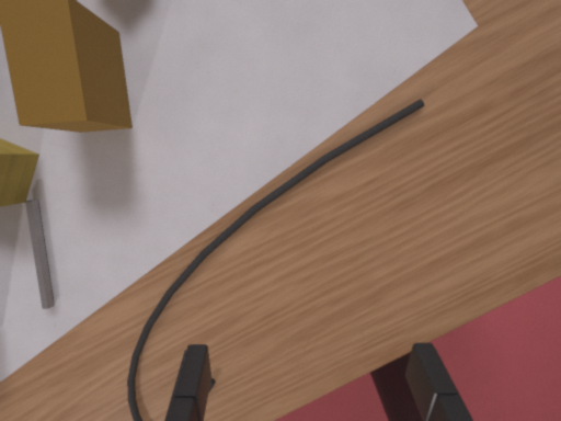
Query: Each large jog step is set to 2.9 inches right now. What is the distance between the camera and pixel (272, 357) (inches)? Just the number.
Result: 10.5
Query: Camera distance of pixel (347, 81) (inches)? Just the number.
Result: 9.1
